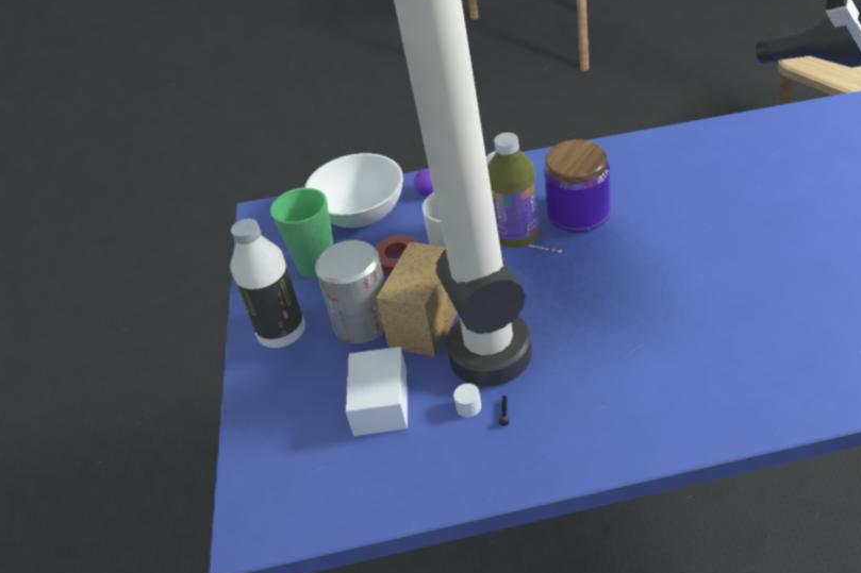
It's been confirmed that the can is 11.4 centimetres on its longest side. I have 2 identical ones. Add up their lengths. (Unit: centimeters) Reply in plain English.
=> It works out to 22.8 centimetres.
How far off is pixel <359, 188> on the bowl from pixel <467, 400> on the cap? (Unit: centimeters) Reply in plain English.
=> I get 40.9 centimetres.
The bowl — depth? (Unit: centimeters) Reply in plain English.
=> The depth is 123.2 centimetres.
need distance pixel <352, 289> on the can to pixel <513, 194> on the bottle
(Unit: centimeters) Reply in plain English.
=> I get 22.3 centimetres.
